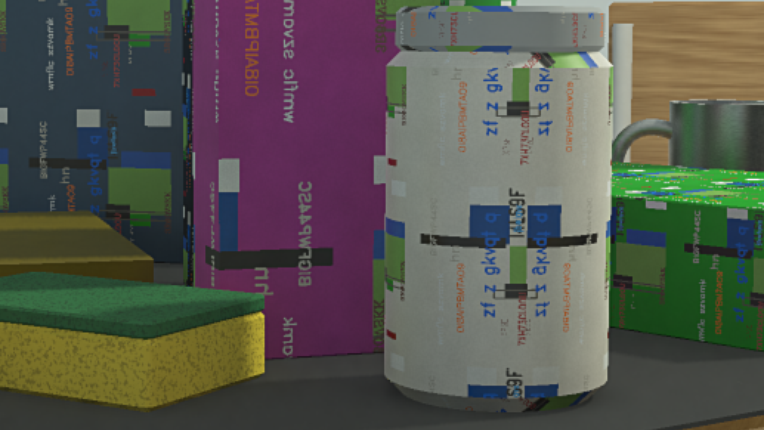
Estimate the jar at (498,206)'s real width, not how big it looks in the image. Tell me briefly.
Maybe 75 mm.
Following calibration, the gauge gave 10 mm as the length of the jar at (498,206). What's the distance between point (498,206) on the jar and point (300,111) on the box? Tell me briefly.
About 120 mm apart.
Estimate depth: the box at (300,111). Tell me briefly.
Roughly 640 mm.
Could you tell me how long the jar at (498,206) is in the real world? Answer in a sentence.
That 10 mm doesn't fit this picture. I'd estimate 133 mm.
